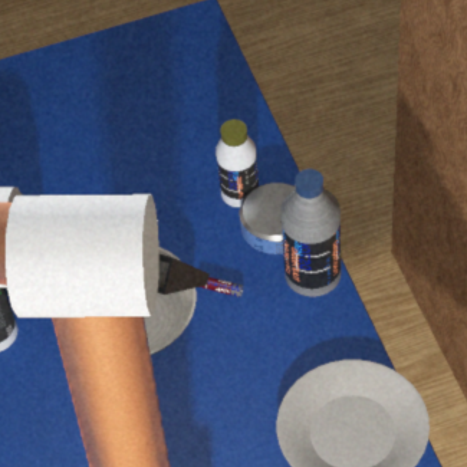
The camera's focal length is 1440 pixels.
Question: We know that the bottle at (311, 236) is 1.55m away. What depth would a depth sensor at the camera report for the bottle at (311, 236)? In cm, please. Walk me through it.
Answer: Depth ≈ 155.0 cm (given)
Answer: 155.0 cm
